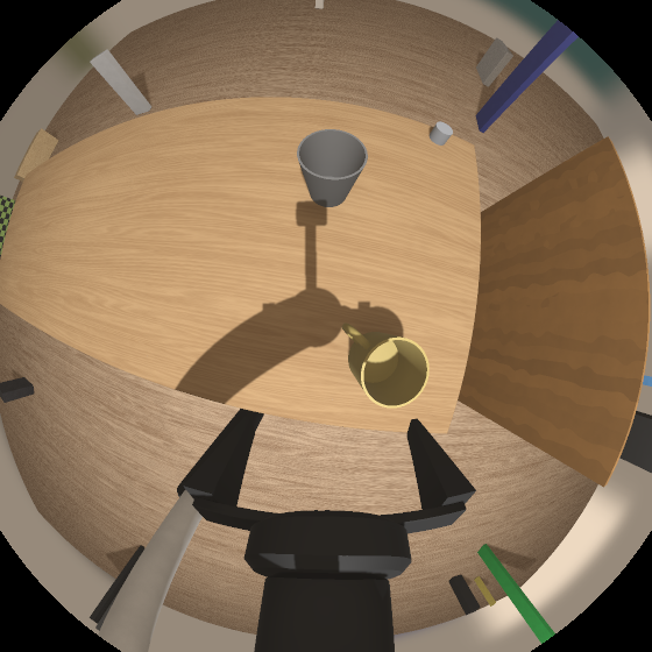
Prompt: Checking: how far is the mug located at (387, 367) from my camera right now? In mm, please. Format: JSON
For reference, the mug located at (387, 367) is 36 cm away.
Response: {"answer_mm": 360}

